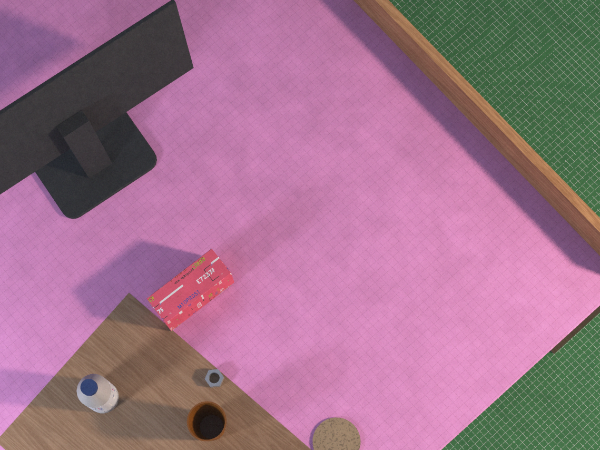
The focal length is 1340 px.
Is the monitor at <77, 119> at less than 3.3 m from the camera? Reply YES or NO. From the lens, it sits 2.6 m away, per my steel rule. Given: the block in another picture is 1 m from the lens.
YES

